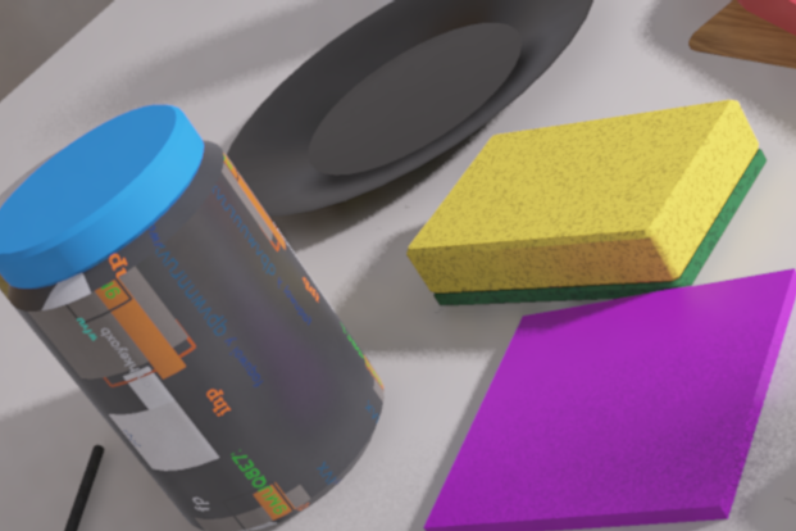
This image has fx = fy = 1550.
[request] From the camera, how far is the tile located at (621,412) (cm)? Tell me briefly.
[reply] Close to 46.8 centimetres.
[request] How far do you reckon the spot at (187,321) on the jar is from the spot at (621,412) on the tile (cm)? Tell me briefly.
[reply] About 13.6 centimetres.
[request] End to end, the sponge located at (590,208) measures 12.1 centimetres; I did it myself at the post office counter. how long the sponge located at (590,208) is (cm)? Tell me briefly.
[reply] It's 12.1 centimetres.
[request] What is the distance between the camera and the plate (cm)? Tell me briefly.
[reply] The depth is 75.9 centimetres.
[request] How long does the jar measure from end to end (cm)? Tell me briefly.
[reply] It's 14.8 centimetres long.
